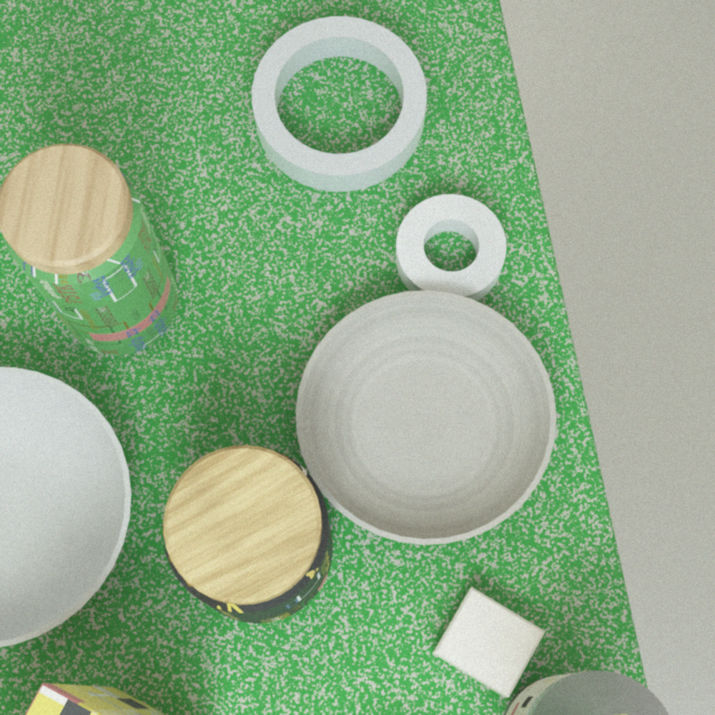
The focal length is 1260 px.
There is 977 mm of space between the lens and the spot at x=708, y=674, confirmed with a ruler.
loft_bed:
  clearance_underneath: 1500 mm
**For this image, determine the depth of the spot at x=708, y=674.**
977 mm.

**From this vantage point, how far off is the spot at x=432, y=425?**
526 mm.

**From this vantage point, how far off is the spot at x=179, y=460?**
525 mm.

